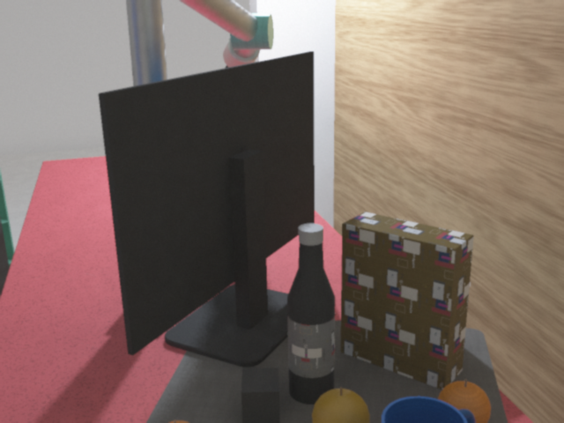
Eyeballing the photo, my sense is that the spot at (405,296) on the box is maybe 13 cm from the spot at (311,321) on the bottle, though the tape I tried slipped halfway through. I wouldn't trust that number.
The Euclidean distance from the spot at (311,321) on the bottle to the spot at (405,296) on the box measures 14 cm.
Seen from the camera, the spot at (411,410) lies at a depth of 68 cm.
